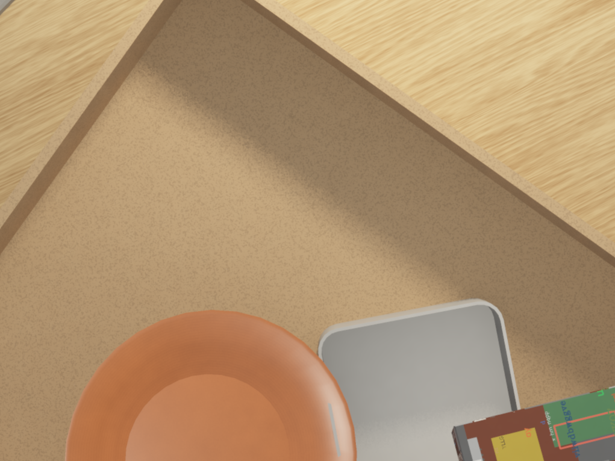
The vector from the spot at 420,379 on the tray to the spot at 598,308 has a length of 13 cm.
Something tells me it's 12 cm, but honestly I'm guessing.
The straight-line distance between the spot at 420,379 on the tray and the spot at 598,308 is 13 cm.
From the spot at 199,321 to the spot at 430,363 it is 17 cm.
